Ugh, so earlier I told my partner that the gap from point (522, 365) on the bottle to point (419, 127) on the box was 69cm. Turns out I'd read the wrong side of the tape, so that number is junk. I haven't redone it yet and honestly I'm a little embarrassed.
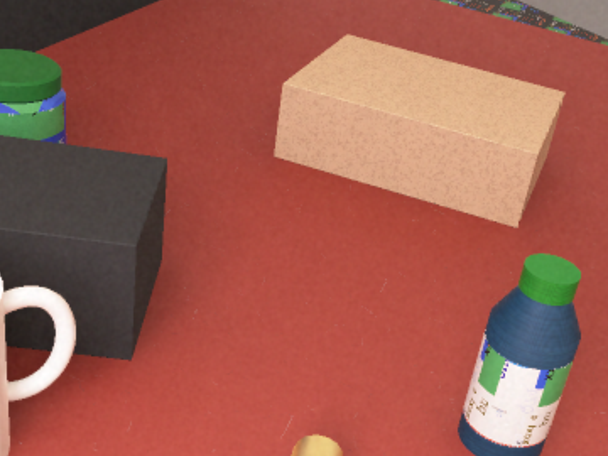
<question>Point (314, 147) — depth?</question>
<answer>approx. 81.5cm</answer>
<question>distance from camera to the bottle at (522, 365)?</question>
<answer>approx. 49cm</answer>
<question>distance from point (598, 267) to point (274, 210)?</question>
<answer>approx. 25.8cm</answer>
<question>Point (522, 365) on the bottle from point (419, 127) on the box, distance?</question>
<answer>approx. 32.2cm</answer>
